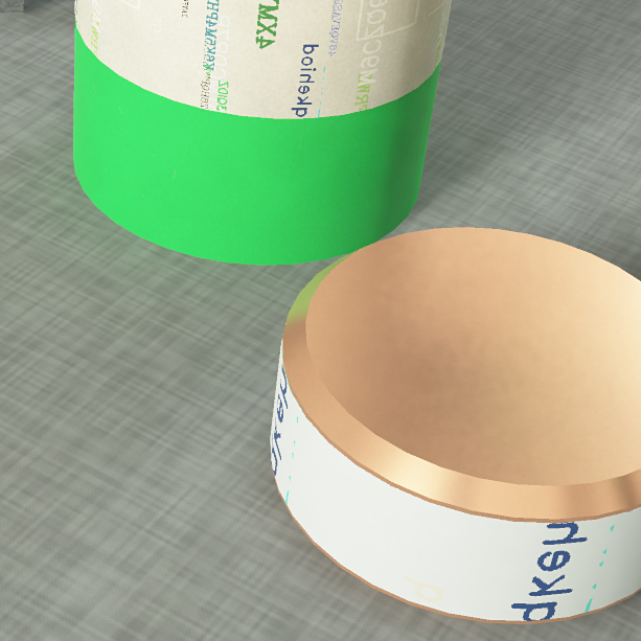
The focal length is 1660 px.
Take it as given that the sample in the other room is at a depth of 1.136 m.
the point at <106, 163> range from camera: 0.387 m
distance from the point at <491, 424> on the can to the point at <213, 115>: 0.106 m
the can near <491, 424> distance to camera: 0.297 m
